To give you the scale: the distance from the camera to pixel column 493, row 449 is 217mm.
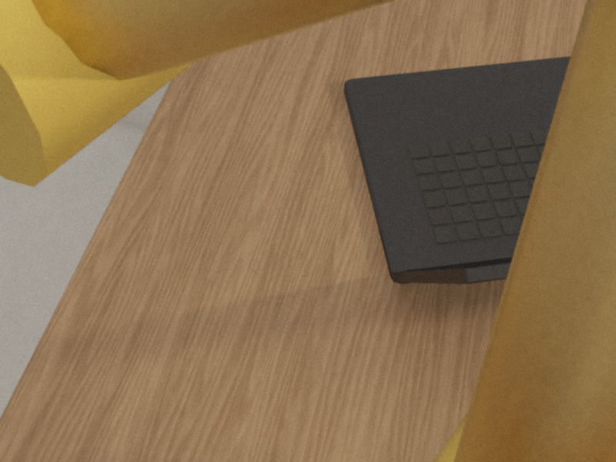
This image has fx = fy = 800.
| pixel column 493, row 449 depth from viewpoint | 217mm. |
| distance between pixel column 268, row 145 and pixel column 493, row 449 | 355mm. |
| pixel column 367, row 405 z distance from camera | 427mm. |
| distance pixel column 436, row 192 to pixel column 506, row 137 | 70mm. |
